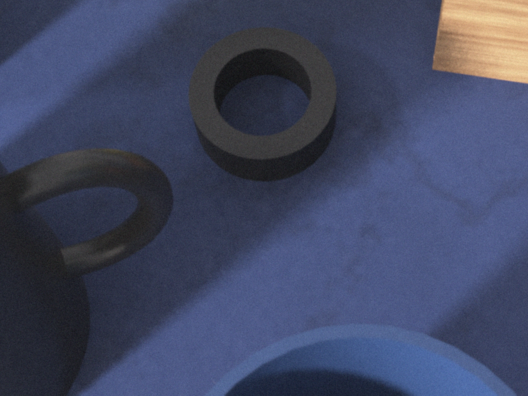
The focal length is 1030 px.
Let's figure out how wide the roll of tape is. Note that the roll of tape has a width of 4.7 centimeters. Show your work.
Actual size ≈ 4.7 cm (from the question)
Answer: 4.7 cm
